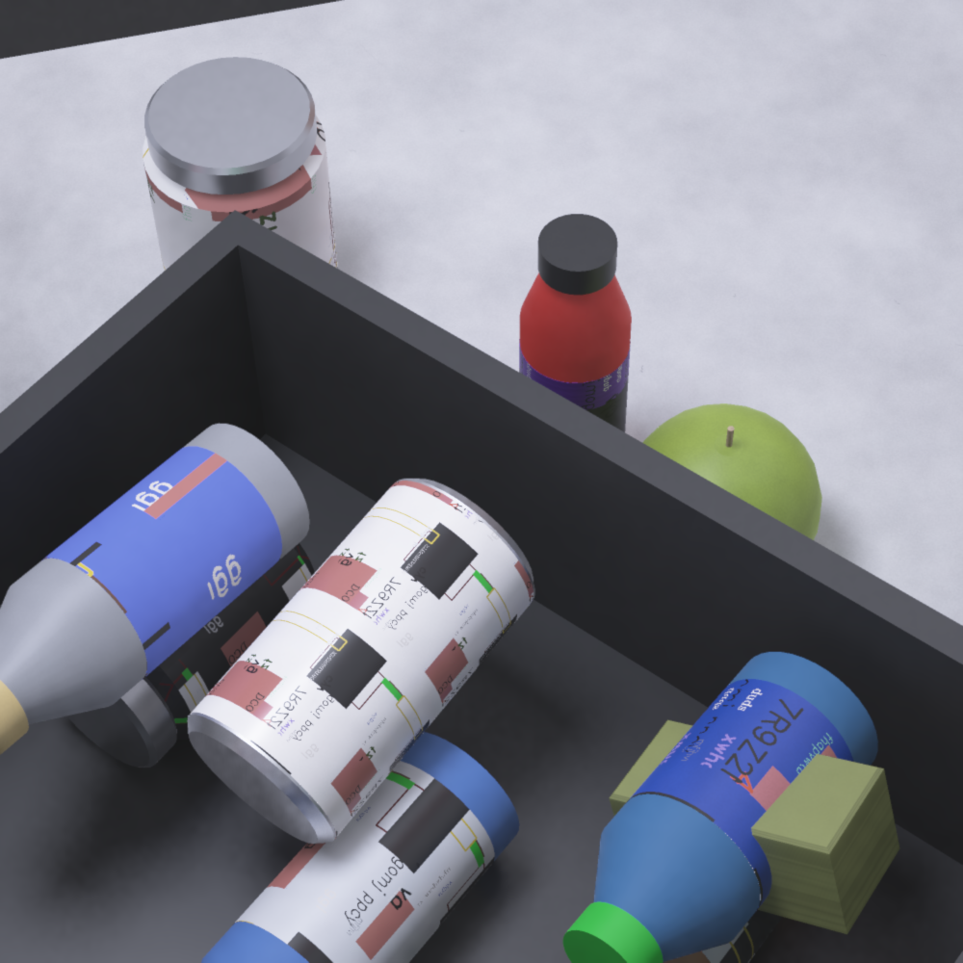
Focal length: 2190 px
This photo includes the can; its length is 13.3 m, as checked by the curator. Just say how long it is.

I think there's been a mix-up: it looks like 13.3cm, not 13.3 m.

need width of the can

Approximately 6.5cm

